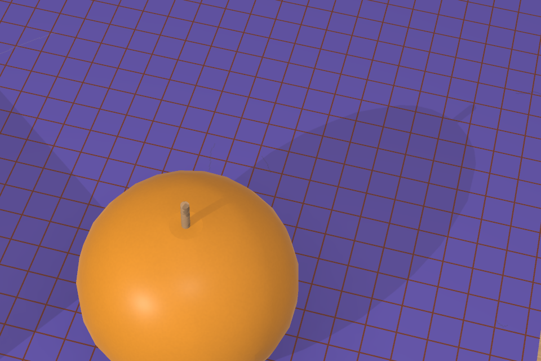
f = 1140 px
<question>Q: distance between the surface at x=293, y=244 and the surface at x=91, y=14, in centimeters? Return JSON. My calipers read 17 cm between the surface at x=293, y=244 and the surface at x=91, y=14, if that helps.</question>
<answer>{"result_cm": 17}</answer>
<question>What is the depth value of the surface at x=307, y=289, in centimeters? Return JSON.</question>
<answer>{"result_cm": 50}</answer>
